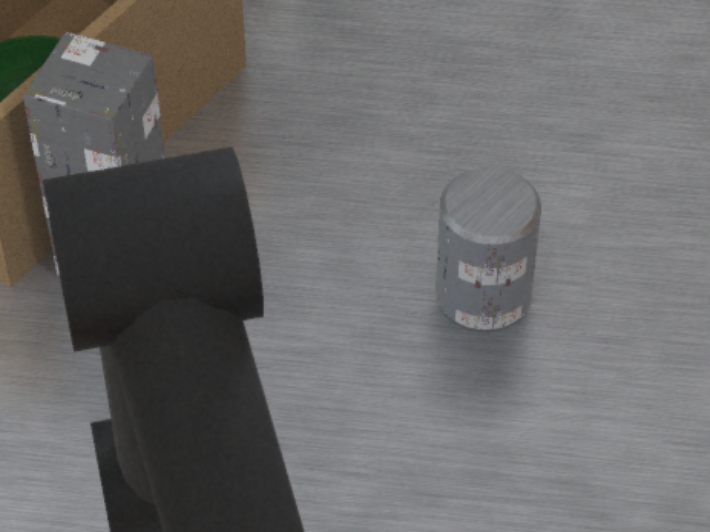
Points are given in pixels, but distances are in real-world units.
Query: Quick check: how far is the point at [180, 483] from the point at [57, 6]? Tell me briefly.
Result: Roughly 929 mm.
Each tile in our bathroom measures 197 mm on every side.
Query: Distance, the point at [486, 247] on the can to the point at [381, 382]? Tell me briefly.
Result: Somewhere around 135 mm.
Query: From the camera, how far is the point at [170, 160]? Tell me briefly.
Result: The point at [170, 160] sits about 872 mm away.
